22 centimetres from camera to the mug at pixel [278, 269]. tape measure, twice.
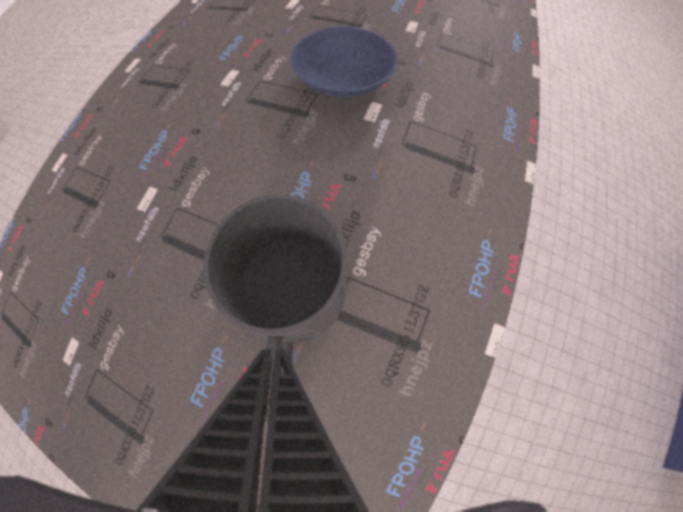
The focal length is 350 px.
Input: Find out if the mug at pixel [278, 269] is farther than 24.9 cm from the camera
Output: No
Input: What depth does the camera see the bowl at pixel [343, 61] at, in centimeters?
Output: It's 28 cm away.
